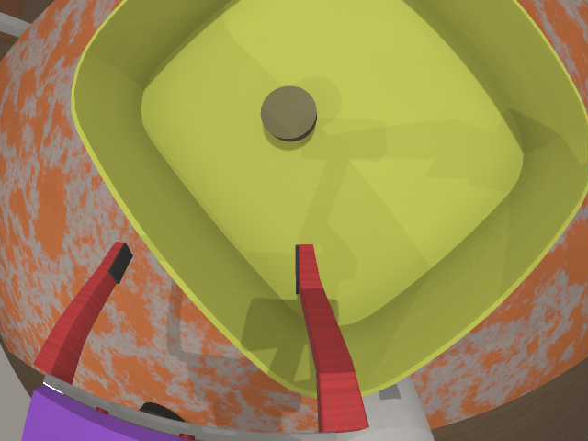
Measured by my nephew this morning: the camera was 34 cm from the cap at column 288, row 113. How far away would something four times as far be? 136 cm
